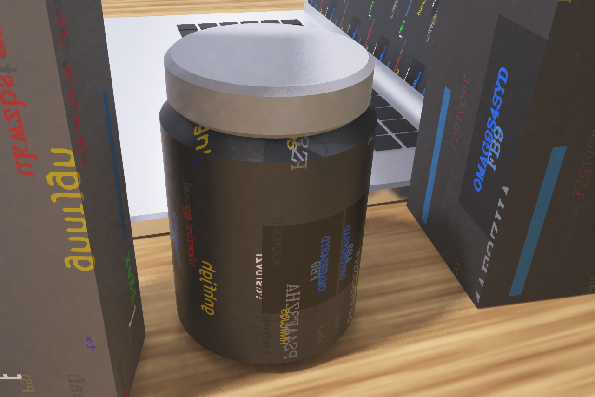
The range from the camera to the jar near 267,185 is 16.6 cm.
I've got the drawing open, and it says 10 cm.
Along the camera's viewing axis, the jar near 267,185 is 10 cm out.
